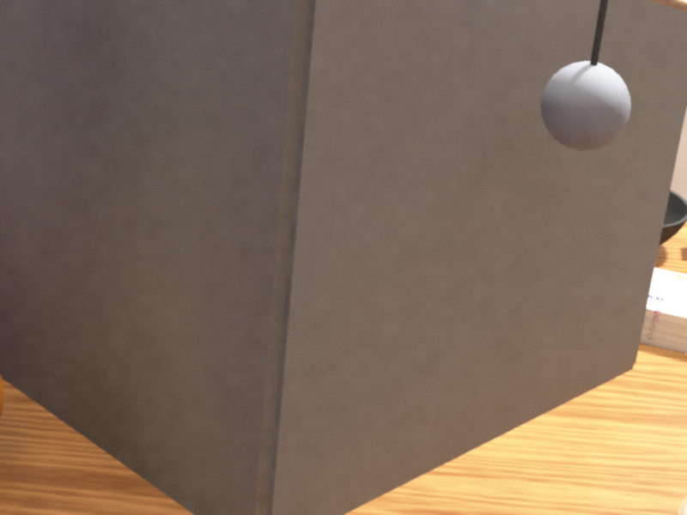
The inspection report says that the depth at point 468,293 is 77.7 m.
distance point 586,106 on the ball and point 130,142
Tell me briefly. 22.4 cm or so.
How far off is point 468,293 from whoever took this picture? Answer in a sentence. 77.7 m can't be right. It looks like about 77.7 cm.
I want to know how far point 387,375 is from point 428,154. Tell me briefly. About 12.1 cm.
